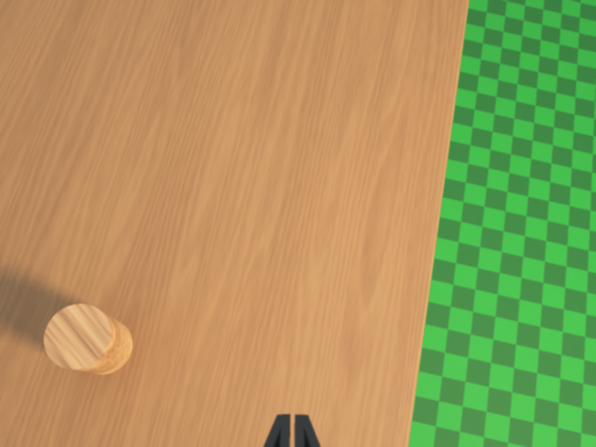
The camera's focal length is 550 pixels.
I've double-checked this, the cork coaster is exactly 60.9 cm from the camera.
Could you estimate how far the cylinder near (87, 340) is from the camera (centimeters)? 29.4 centimeters.
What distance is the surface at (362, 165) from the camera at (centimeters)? 39.8 centimeters.
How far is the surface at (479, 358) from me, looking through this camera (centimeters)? 123.6 centimeters.
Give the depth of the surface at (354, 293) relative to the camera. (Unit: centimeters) 36.8 centimeters.
